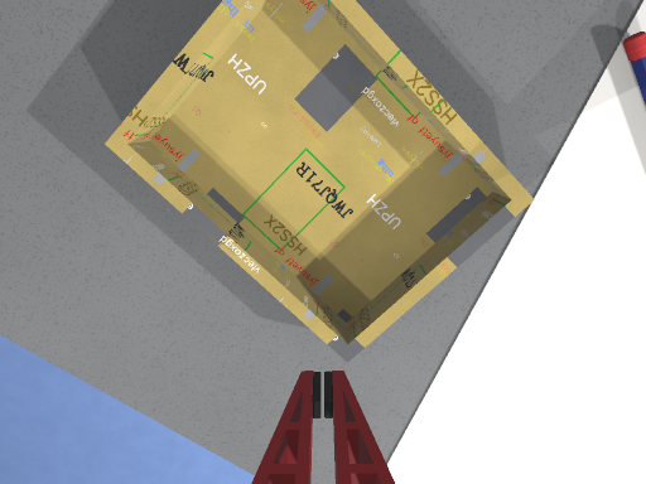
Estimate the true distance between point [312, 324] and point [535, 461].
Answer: Close to 18.1 centimetres.
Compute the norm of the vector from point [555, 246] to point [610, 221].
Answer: About 3.1 centimetres apart.
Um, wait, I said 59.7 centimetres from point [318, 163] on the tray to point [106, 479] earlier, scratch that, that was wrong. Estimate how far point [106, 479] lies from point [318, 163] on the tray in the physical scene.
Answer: About 158.3 centimetres apart.
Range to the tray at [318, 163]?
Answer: The tray at [318, 163] sits about 23 centimetres away.
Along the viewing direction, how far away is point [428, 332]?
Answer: Close to 25.8 centimetres.
